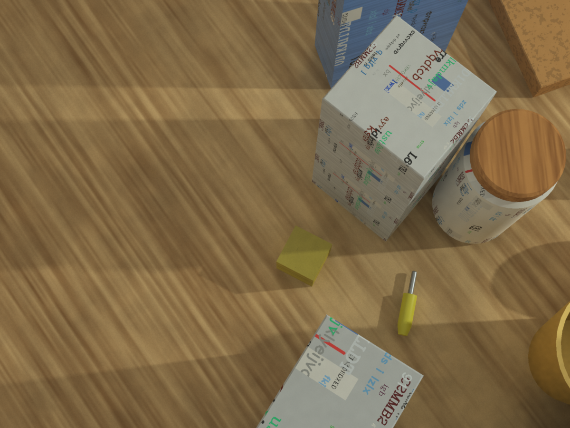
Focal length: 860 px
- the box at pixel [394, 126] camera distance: 0.48 m
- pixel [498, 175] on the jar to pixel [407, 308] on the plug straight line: 0.15 m
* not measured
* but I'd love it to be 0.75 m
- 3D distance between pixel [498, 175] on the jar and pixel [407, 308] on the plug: 0.15 m
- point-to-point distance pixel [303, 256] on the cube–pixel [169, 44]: 0.21 m
